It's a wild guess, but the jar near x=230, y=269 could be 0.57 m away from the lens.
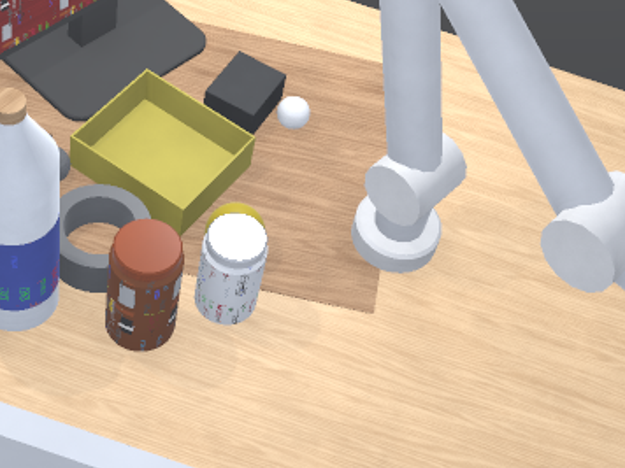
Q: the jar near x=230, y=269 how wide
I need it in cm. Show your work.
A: Depth ≈ 131.2 cm
Endpoints: (200, 264), (263, 274)
Apparent size = √((263 − 200)² + (274 − 264)²) = 64 px
Focal length ≈ 1290 px
True size = depth × apparent size ÷ focal length = 131.2 × 64 ÷ 1290 = 6.5 cm
